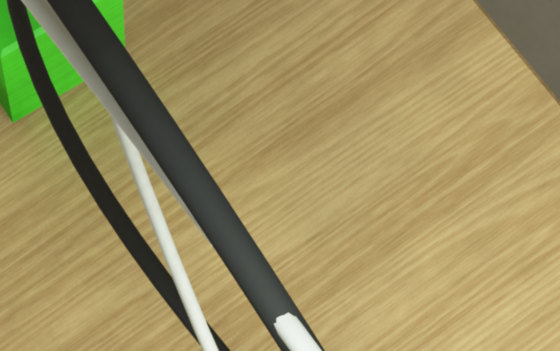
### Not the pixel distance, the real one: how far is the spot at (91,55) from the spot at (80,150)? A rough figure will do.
about 6 inches

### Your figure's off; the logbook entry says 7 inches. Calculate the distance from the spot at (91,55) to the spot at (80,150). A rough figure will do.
7 inches

